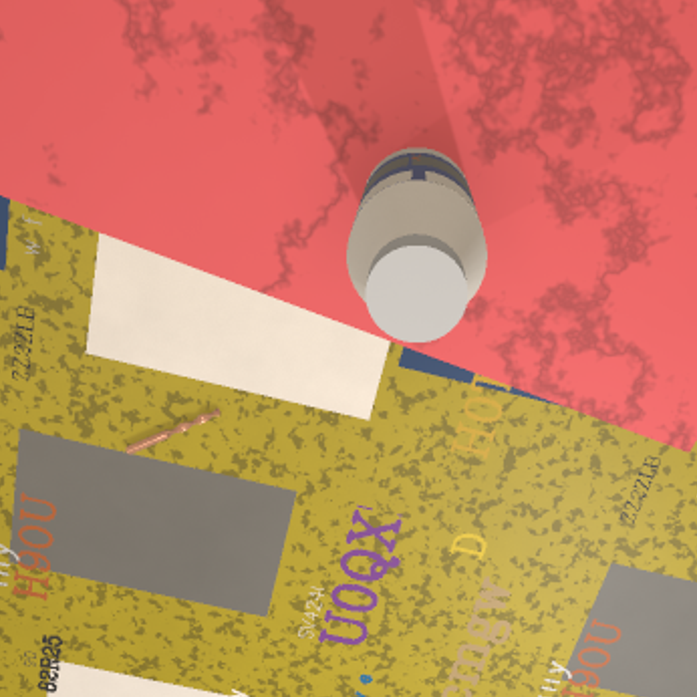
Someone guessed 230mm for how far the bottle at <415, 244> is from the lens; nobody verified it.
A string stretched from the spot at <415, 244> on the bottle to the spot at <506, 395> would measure 176mm.
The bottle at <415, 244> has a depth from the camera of 229mm.
